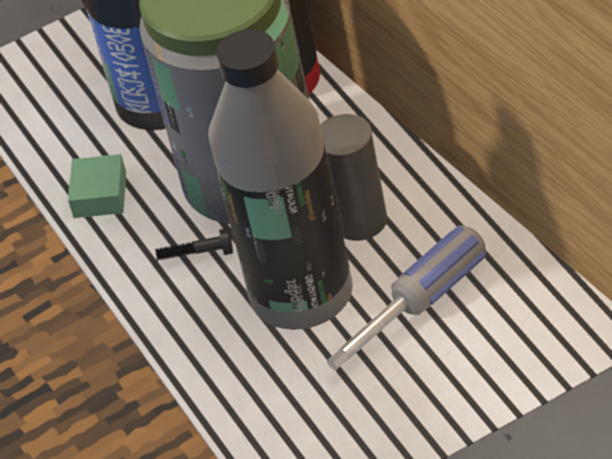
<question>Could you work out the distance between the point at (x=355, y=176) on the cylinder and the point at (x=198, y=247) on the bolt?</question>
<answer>roughly 0.1m</answer>
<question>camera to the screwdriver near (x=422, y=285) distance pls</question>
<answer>That's 1.43m.</answer>
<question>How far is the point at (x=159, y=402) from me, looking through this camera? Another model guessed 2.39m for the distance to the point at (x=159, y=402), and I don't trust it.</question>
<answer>Depth: 2.35m.</answer>
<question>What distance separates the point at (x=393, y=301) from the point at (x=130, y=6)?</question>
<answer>Approximately 0.24m.</answer>
